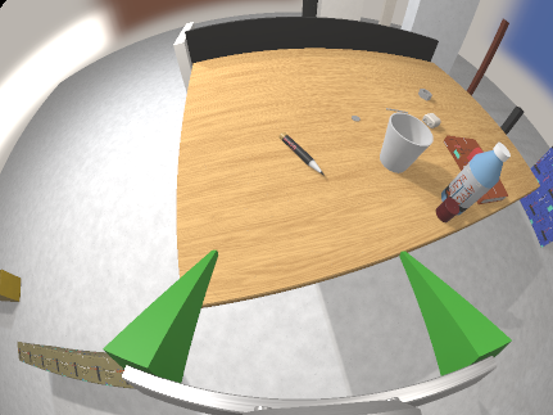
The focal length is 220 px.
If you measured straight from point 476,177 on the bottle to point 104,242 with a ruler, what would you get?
1.461 meters.
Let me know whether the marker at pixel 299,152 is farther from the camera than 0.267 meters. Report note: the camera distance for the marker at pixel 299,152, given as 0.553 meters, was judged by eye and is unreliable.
Yes.
